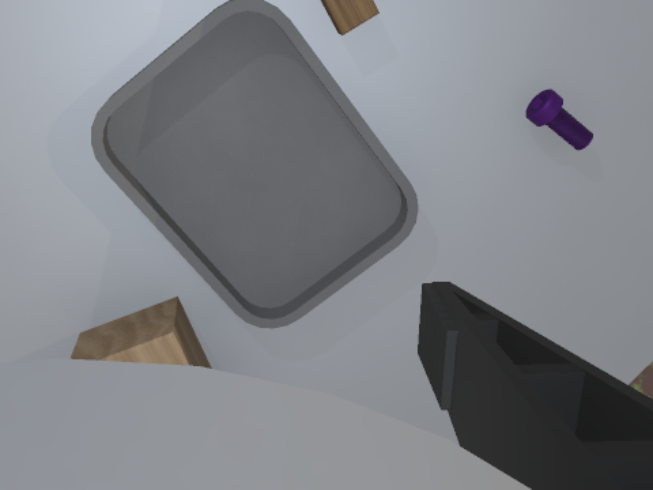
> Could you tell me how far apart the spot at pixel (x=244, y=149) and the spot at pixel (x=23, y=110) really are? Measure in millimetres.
92
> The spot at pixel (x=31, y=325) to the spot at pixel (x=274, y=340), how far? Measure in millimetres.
113
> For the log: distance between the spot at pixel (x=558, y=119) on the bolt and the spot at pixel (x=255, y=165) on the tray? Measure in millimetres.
132
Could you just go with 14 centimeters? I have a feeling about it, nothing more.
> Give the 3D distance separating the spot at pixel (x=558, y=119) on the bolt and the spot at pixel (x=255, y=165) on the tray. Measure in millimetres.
132
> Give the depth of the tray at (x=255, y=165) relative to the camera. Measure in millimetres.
310
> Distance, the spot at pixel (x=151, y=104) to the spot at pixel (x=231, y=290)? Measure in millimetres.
89
